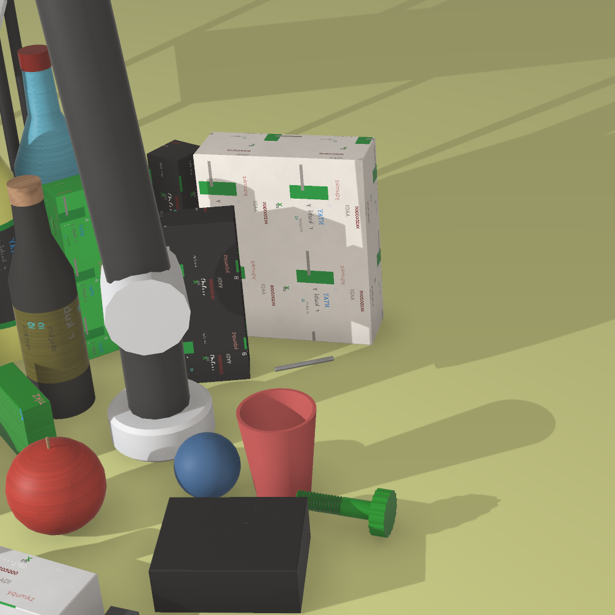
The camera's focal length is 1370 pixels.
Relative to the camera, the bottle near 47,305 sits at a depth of 1.23 m.
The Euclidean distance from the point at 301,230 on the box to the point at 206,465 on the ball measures 0.292 m.
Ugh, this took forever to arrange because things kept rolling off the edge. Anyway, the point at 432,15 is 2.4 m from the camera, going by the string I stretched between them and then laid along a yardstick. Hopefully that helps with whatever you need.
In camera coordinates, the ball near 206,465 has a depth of 1.181 m.
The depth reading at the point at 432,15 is 2.4 m.
